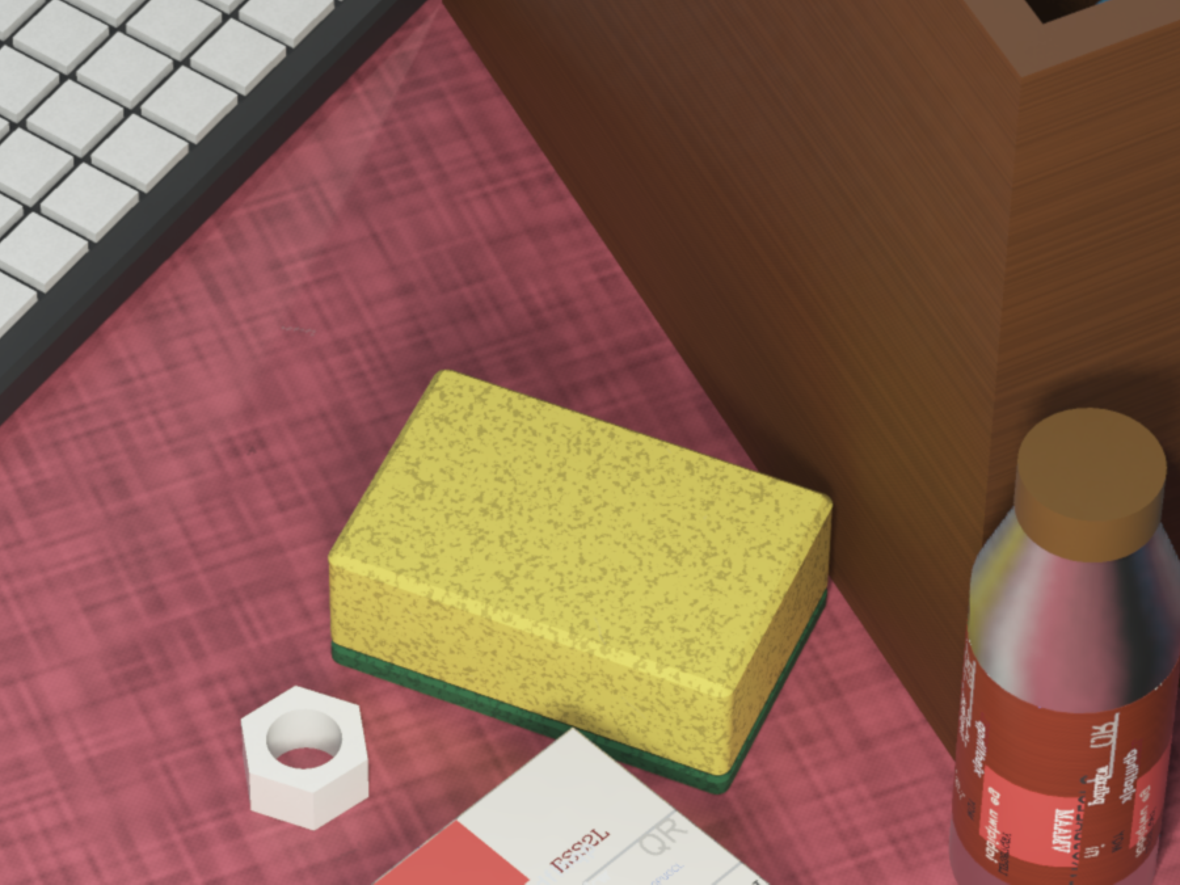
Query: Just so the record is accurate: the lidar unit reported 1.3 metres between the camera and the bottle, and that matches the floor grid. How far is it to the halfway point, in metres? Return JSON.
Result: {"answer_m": 0.65}
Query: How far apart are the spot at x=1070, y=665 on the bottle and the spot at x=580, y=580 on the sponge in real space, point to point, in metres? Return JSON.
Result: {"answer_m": 0.12}
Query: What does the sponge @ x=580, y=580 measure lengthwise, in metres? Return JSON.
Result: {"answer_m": 0.09}
